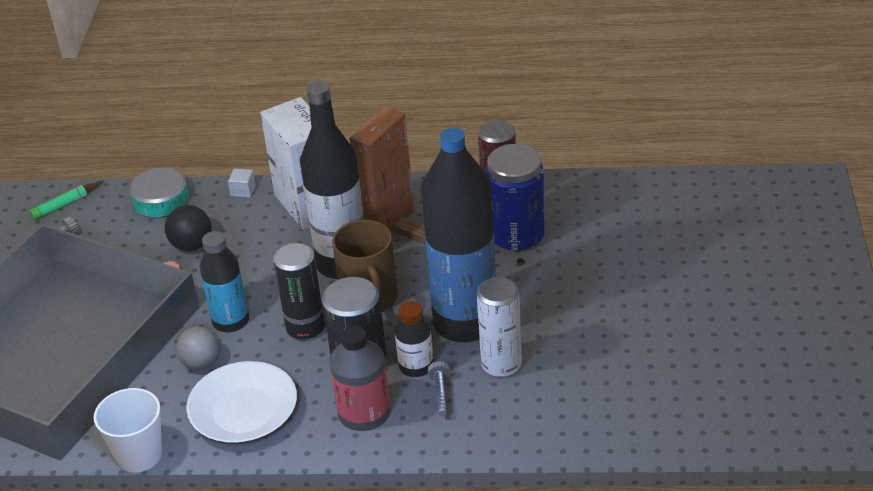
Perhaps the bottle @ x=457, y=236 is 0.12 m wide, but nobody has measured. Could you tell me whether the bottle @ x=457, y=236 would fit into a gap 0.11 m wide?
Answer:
yes
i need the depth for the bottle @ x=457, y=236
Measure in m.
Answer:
1.88 m
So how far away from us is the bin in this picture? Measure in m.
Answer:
2.06 m
